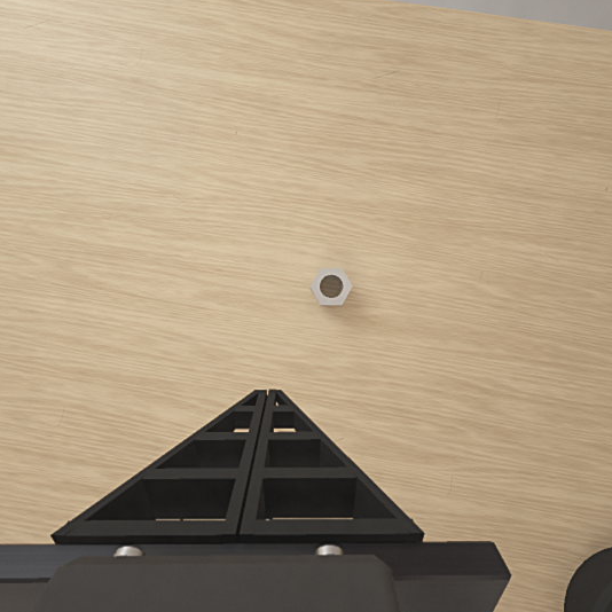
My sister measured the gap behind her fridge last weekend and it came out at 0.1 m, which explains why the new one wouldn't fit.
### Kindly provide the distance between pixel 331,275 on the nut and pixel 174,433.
0.161 m.

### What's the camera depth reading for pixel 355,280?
0.214 m.

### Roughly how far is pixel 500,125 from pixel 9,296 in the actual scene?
0.396 m.

